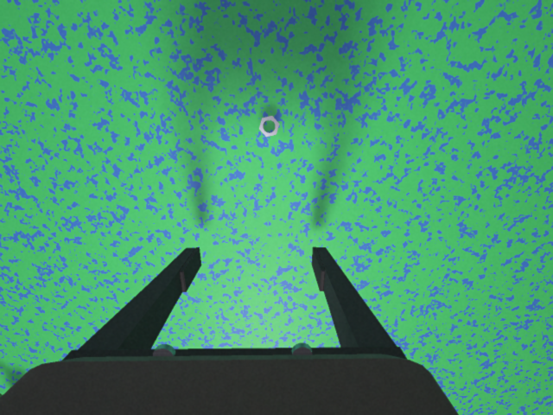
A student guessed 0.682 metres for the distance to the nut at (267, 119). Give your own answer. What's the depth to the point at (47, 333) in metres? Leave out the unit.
0.166

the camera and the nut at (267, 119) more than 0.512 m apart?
No

